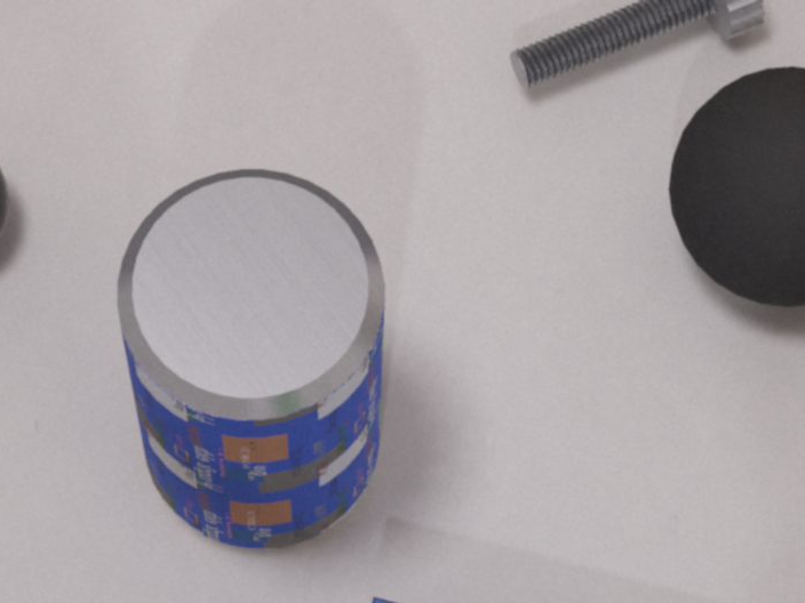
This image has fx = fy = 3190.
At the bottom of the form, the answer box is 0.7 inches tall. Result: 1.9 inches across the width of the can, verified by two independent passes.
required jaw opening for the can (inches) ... 1.9
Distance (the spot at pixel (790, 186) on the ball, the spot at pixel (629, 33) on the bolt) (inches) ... 2.7
